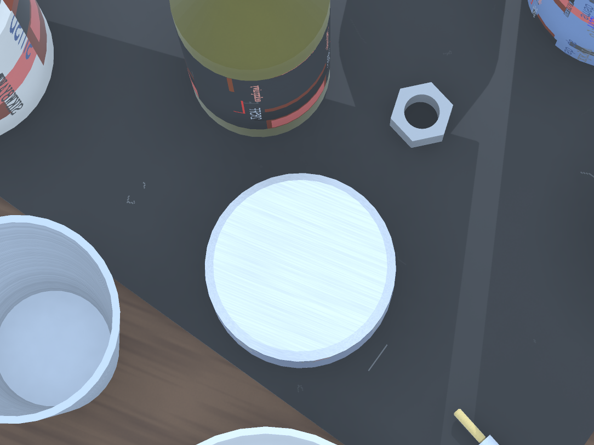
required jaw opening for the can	0.084 metres
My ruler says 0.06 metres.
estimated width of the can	0.06 metres
